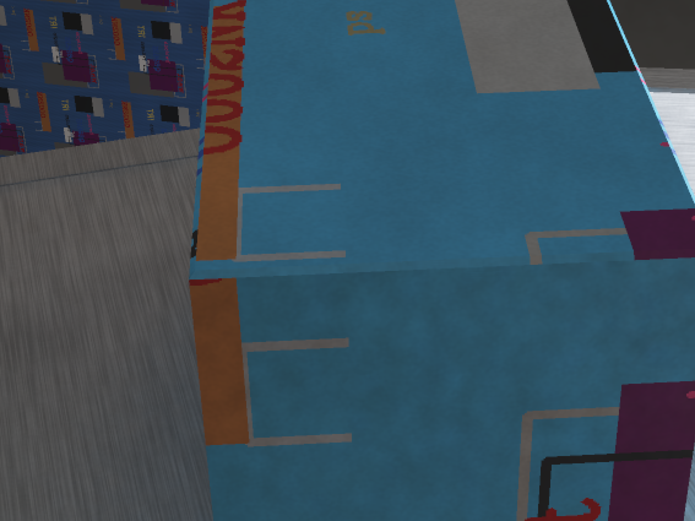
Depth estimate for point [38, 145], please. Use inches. 35.2 in, roughly.
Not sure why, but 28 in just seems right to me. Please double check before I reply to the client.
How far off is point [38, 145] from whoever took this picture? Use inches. I'd say 35.2 in.
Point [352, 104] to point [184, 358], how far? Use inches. Roughly 4.9 in in a straight line.
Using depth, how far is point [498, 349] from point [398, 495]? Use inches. They're about 1.1 in apart.
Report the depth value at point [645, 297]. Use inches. I'd estimate 7.5 in.
